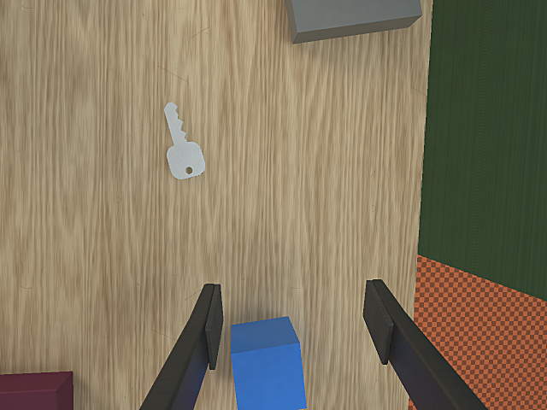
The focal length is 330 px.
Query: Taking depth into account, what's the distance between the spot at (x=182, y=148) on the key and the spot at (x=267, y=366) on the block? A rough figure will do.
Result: 0.13 m.
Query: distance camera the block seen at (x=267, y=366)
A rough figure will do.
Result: 0.17 m.
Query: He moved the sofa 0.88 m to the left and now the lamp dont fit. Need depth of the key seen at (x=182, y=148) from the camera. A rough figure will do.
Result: 0.19 m.
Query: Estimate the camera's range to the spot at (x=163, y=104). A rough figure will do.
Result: 0.19 m.
